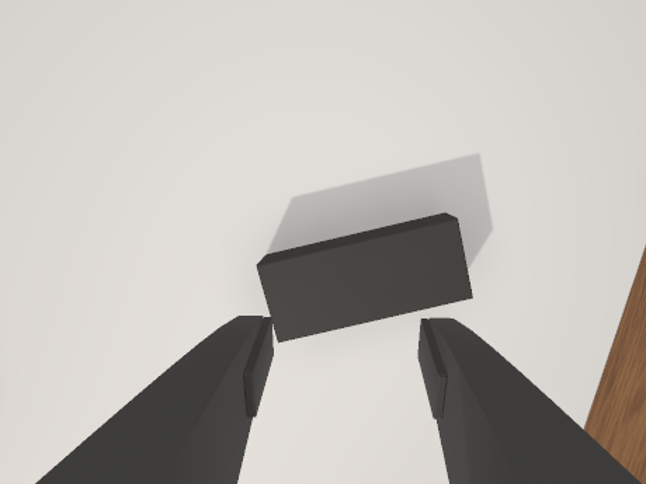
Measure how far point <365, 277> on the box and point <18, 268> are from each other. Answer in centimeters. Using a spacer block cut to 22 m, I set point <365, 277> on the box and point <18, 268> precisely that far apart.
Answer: It looks closer to 22 centimetres, so I'd double-check that 22 m.
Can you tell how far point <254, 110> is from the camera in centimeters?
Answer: 25 centimetres.
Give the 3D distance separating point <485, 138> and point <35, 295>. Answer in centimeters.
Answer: 30.1 centimetres.
